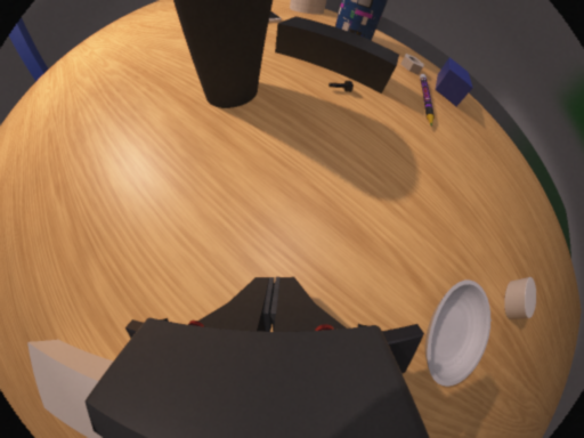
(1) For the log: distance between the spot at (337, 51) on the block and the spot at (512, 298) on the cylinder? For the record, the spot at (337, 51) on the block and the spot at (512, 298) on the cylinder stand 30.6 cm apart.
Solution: 30.6 cm.
